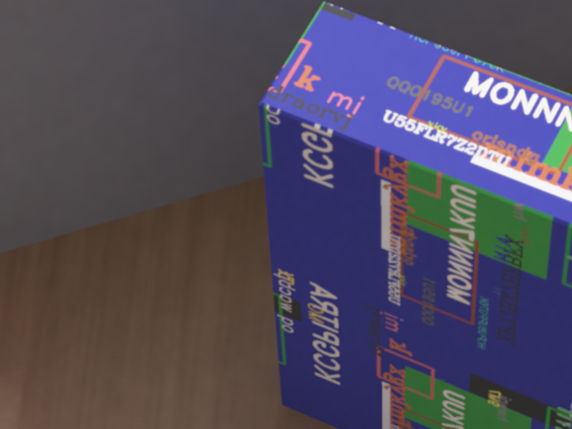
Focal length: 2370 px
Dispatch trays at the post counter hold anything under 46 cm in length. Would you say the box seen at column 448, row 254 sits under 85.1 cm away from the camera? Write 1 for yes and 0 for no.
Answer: 1
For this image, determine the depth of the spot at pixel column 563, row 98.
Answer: Around 63.2 cm
